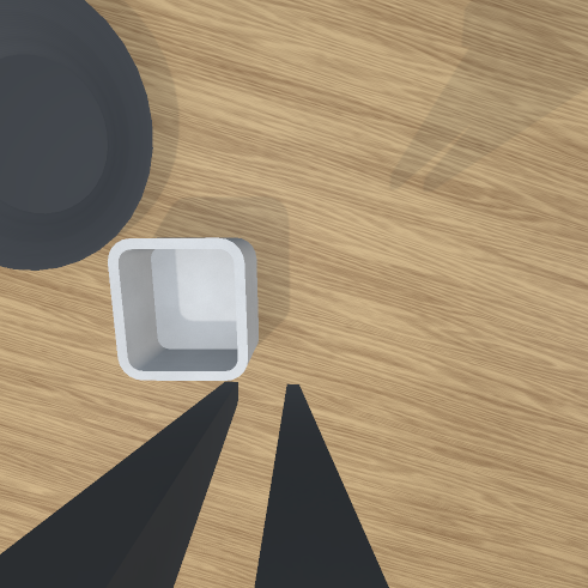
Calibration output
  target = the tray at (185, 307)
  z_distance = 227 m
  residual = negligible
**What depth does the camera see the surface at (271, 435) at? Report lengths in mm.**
Approximately 248 millimeters.

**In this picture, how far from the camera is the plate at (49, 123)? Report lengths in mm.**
It's roughly 205 millimeters from the lens.

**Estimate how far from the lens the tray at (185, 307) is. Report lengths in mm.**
That 227 m doesn't fit this picture. I'd estimate 227 millimeters.

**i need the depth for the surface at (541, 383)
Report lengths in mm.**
It's about 227 millimeters away.

